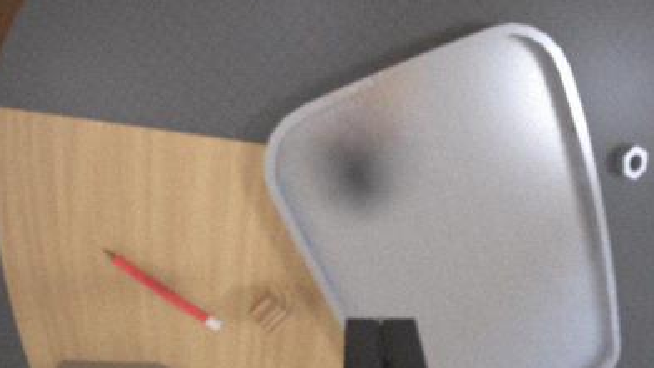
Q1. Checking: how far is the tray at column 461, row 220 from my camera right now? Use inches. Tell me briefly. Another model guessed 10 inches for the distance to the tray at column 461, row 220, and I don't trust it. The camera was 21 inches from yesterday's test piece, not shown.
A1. 8.8 inches from the camera.

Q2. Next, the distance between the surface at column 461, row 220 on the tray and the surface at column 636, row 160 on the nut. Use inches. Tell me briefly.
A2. About 5.1 inches.

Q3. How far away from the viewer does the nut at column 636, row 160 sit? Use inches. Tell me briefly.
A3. About 8.3 inches.

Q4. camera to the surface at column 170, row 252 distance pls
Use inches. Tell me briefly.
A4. Close to 9.4 inches.

